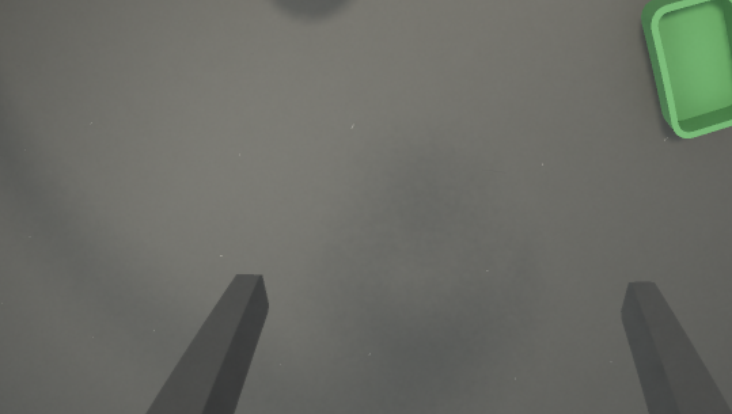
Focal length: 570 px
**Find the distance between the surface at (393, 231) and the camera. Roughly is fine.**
21 inches

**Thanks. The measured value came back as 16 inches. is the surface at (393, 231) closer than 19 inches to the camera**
Yes

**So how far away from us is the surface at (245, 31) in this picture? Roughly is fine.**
14 inches

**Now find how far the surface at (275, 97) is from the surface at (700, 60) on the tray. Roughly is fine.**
11 inches

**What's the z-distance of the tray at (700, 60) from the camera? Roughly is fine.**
12 inches

